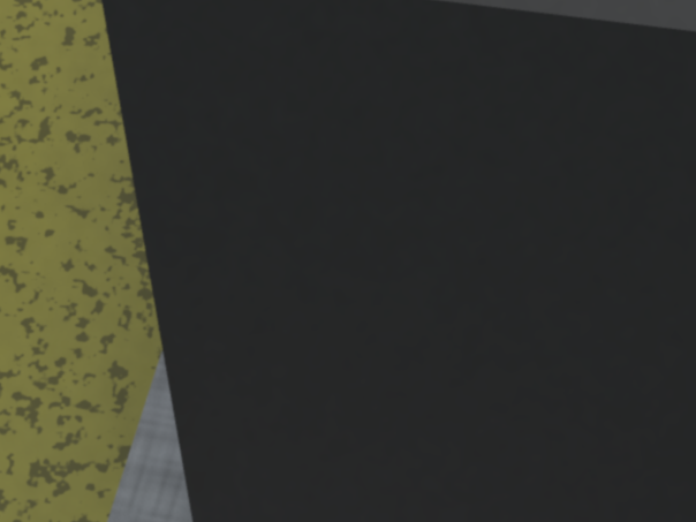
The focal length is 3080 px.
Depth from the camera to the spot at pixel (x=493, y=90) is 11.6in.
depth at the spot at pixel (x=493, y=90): 11.6in
